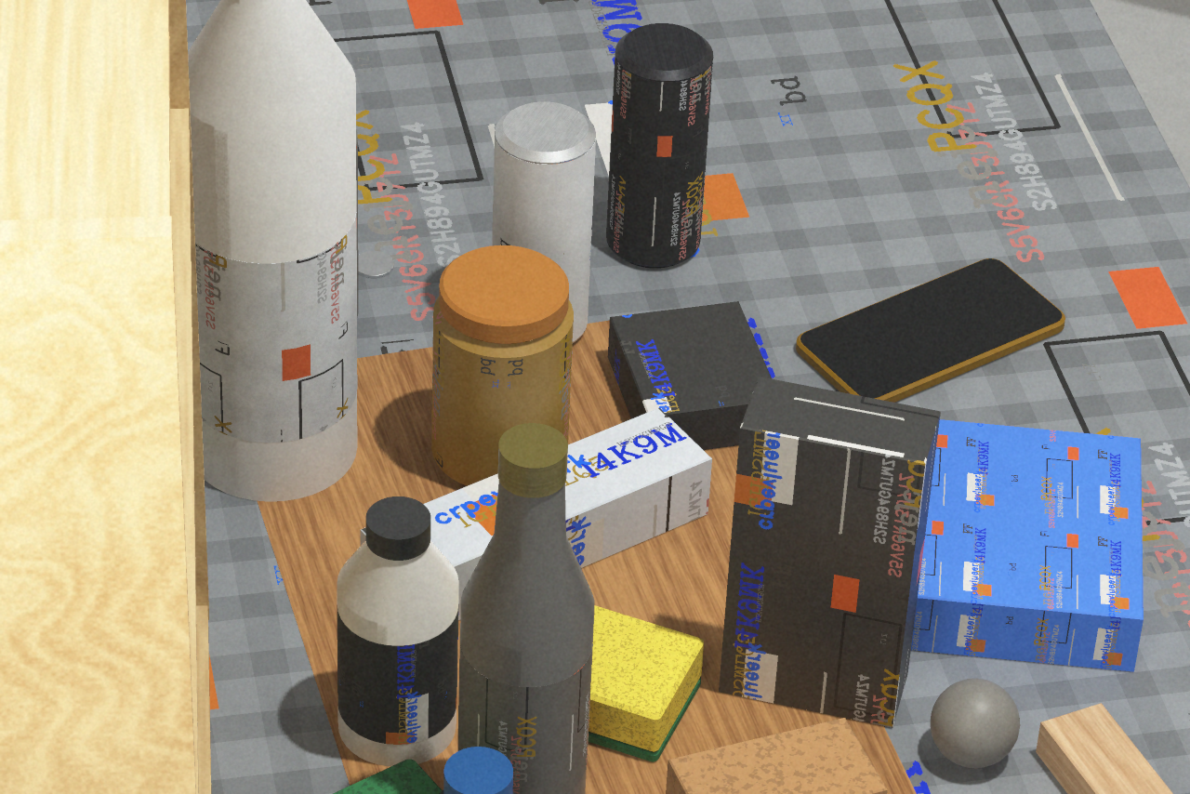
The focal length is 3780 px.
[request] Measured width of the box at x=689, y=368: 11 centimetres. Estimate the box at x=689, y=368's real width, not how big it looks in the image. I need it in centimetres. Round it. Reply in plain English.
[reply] The box at x=689, y=368 has a width of 11 centimetres.
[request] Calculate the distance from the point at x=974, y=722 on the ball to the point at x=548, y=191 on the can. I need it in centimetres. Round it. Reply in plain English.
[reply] The vector from the point at x=974, y=722 on the ball to the point at x=548, y=191 on the can has a length of 53 centimetres.
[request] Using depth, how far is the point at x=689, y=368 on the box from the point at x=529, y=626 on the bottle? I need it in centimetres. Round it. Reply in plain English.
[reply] A straight line from the point at x=689, y=368 on the box to the point at x=529, y=626 on the bottle would be 50 centimetres long.
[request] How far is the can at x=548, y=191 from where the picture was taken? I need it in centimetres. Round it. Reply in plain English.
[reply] The depth at the can at x=548, y=191 is 274 centimetres.
